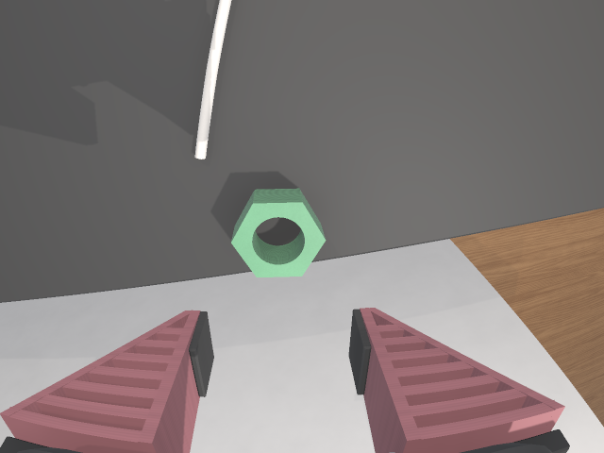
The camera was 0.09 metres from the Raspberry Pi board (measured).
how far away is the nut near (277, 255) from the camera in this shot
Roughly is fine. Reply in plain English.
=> The range from the camera to the nut near (277, 255) is 0.19 metres.
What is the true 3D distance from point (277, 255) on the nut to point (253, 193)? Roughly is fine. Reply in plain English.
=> Measured in 3D, the distance from point (277, 255) on the nut to point (253, 193) is 0.03 metres.
